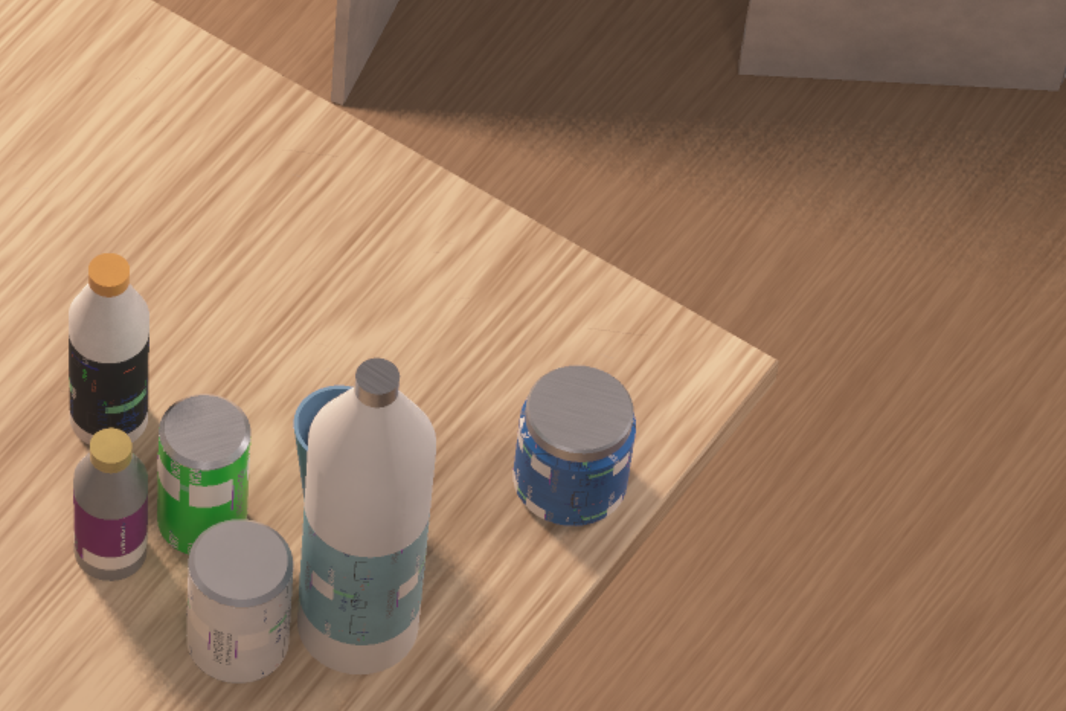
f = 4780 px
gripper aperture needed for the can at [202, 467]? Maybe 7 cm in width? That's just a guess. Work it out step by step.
Distance ~ 342.6 cm
Endpoints: (159, 473), (247, 475)
Size in the image = sqrt((247 - 159)**2 + (475 - 473)**2) = 88 px
Actual size = distance * size in the image / focal length = 342.6 * 88 / 4780 = 6.3 cm
